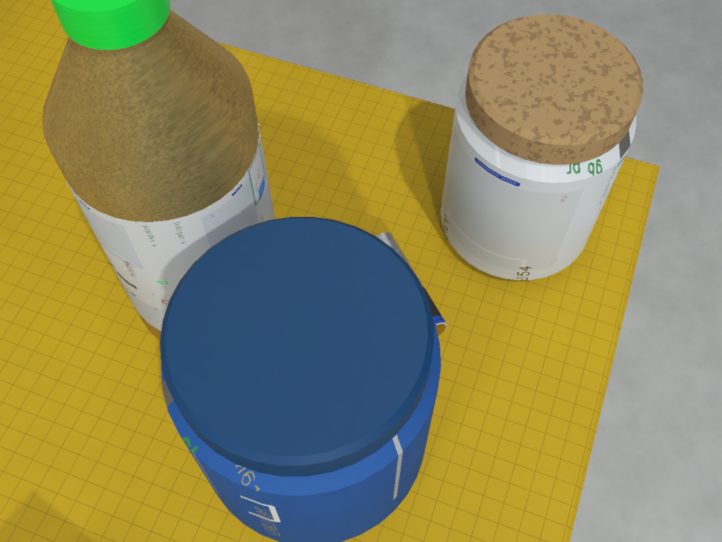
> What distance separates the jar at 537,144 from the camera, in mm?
278 mm
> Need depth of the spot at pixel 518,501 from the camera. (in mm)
312 mm
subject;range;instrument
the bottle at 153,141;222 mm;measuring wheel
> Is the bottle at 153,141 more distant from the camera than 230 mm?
no
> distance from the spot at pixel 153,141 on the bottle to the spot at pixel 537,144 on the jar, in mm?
122 mm
